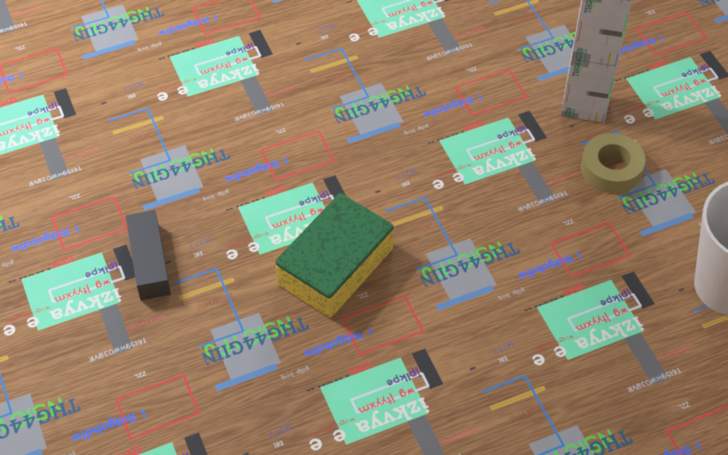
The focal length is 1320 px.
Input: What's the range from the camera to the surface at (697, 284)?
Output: 120.5 cm
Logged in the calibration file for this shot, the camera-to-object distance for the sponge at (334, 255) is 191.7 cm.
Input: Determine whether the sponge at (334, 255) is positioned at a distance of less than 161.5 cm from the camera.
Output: no
